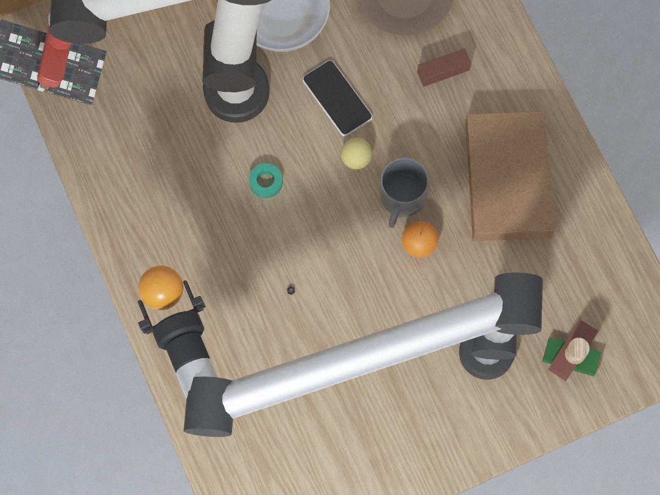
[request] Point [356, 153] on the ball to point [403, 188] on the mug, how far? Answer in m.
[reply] Just about 0.11 m.
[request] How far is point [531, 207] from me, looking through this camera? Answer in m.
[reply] Looks like 2.72 m.
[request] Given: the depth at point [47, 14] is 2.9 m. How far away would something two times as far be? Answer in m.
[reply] Going by the figure you gave, it's 5.8 m.
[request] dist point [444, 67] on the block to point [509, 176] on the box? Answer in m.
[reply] 0.24 m
